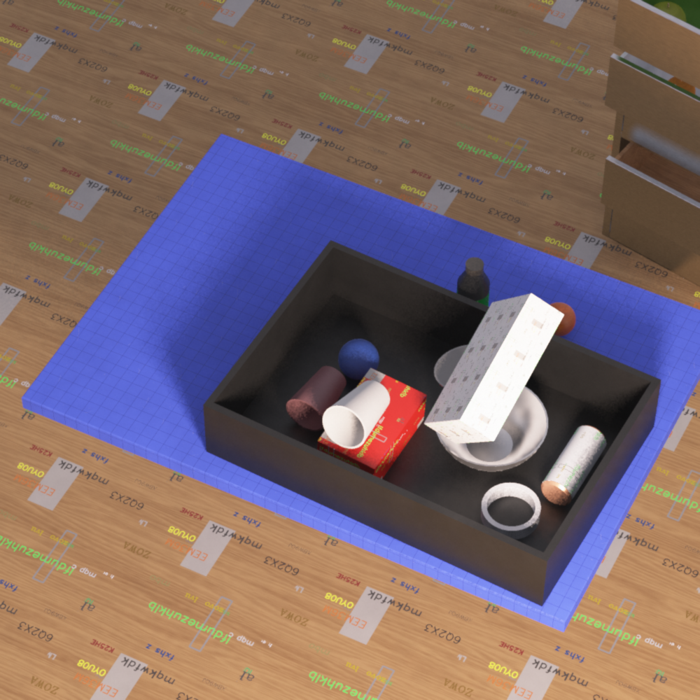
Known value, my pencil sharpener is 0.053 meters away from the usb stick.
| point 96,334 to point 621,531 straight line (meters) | 1.21 |
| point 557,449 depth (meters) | 3.98 |
